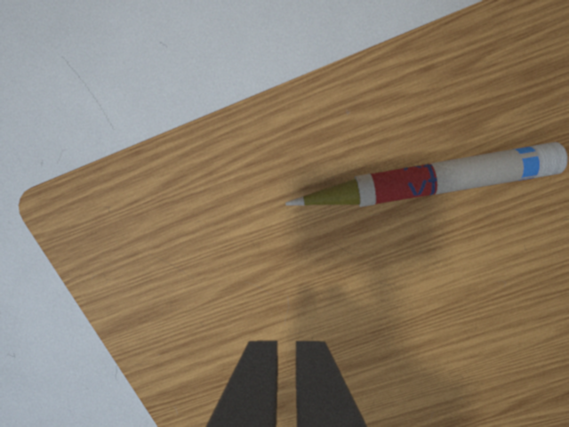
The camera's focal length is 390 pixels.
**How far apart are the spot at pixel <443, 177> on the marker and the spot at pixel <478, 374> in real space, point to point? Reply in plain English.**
Close to 13.4 cm.

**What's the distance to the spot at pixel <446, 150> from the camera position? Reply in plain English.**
It's about 19.1 cm away.

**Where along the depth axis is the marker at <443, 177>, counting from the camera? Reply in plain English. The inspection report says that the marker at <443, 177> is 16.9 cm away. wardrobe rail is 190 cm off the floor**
You said it's 16.9 cm.

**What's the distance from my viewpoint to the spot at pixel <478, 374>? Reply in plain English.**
The depth is 22.1 cm.

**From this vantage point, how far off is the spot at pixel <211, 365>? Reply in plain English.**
The depth is 21.9 cm.

